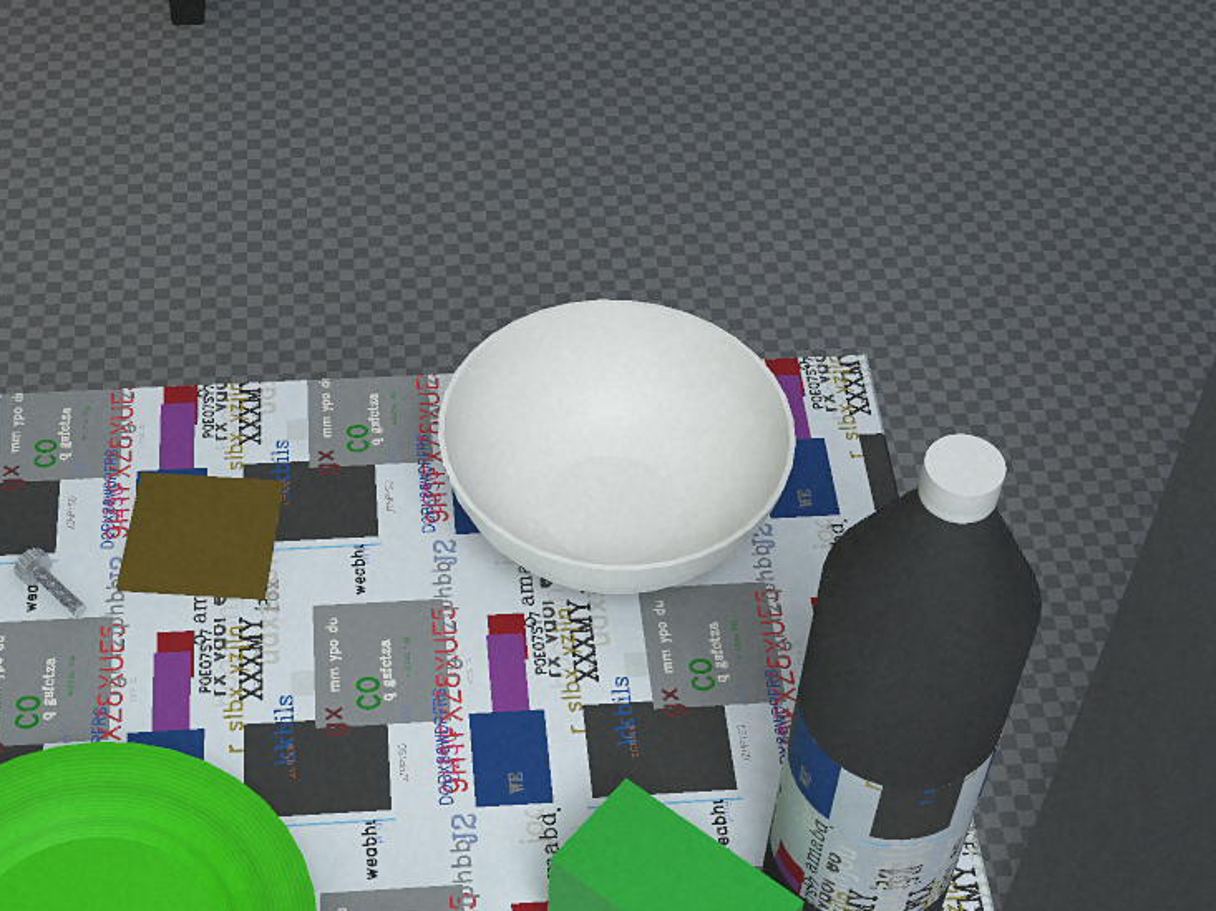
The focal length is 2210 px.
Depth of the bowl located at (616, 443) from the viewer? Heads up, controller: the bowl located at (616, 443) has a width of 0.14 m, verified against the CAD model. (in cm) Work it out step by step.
Physical span = 14.0 cm (as stated)
Opposite edges: (440, 447), (793, 447)
Span in the image = 793 - 440 = 353 px
Depth = focal length · physical span / span in the image = 2210 · 14.0 / 353 = 87.6 cm
